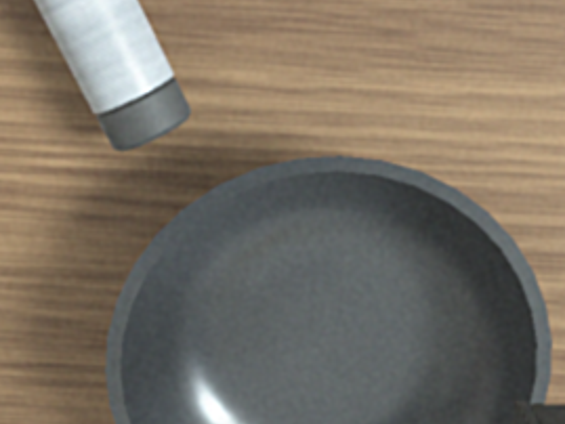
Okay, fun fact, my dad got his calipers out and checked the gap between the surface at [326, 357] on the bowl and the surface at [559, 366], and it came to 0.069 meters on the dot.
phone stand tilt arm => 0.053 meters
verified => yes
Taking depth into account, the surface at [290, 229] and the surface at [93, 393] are 0.077 meters apart.
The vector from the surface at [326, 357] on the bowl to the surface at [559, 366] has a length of 0.069 meters.
